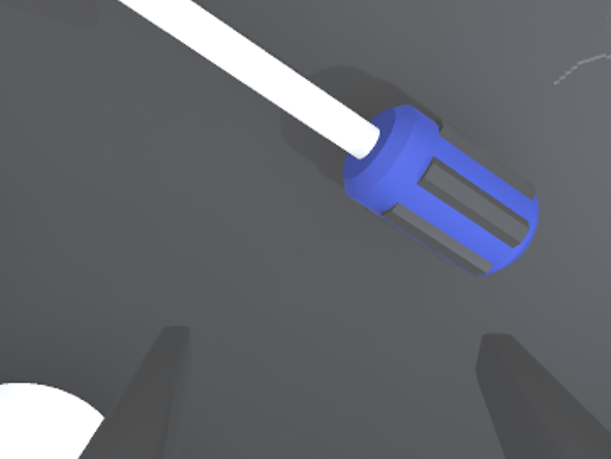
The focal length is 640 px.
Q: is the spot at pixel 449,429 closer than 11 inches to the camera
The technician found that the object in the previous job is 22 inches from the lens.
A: yes
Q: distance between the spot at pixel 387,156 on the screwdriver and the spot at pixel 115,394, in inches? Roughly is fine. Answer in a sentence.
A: It's about 5 inches.
